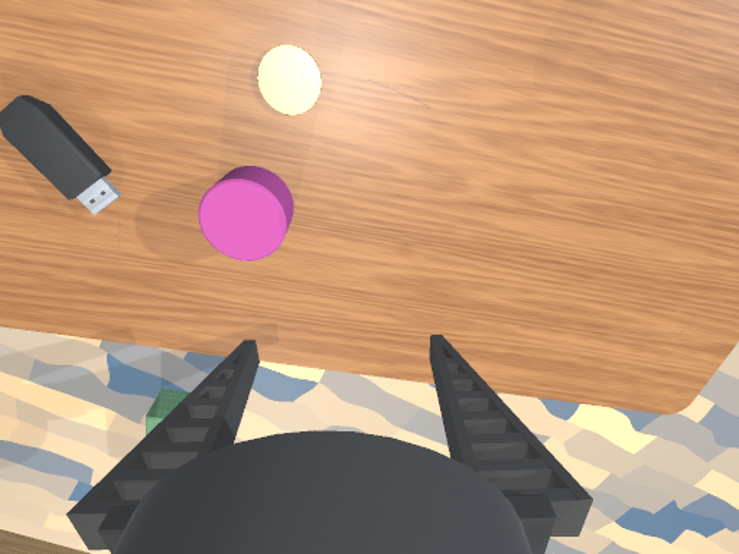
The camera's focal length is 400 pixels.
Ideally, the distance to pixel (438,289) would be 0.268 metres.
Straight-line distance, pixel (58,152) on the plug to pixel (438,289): 0.164 metres.
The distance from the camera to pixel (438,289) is 0.194 metres.
